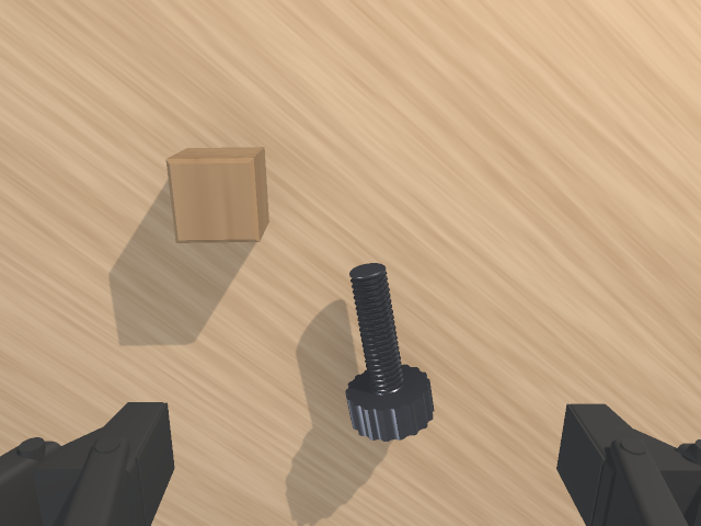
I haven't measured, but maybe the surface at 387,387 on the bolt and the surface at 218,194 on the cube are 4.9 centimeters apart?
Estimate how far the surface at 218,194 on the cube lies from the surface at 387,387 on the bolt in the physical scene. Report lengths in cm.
The Euclidean distance from the surface at 387,387 on the bolt to the surface at 218,194 on the cube measures 8.2 centimeters.

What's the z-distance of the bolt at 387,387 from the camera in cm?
The distance from the camera to the bolt at 387,387 is 18.8 centimeters.

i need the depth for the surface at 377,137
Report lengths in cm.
The z-distance from the camera to the surface at 377,137 is 18 centimeters.

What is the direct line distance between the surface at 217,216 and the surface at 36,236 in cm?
Measured in 3D, the distance from the surface at 217,216 to the surface at 36,236 is 7.2 centimeters.

